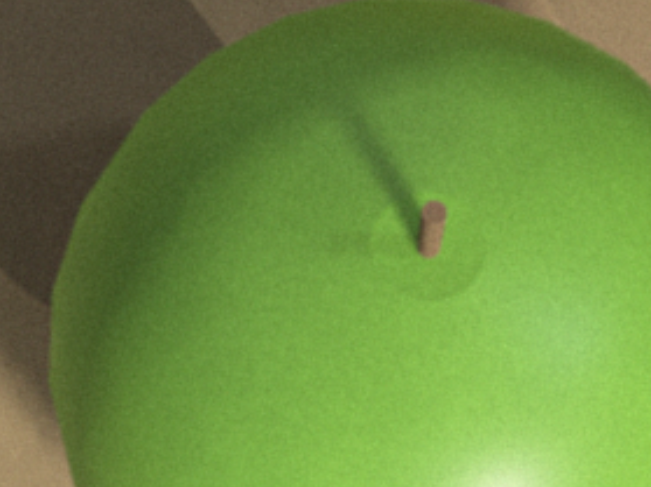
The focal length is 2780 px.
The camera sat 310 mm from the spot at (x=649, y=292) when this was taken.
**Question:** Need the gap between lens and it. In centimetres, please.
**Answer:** 31 cm

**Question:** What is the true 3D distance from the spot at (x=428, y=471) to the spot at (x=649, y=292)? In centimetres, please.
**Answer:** 3.2 cm

